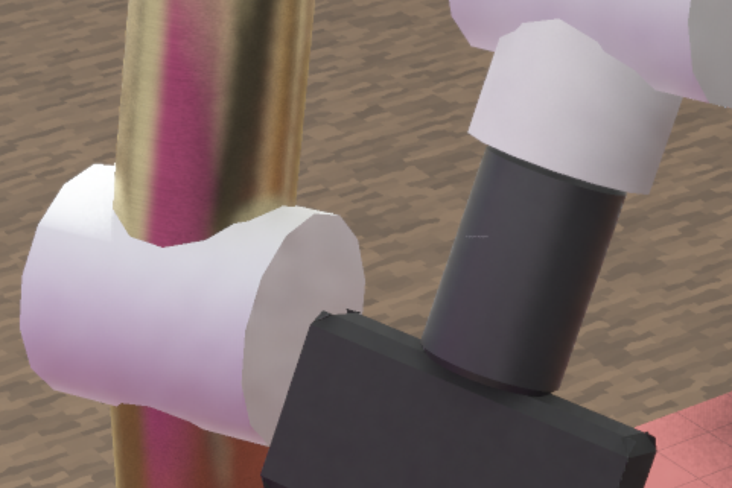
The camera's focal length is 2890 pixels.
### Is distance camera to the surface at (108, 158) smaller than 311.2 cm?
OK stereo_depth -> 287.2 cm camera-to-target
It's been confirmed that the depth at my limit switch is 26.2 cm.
Yes

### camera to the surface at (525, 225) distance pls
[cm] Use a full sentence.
Seen from the camera, the surface at (525, 225) lies at a depth of 75.6 cm.

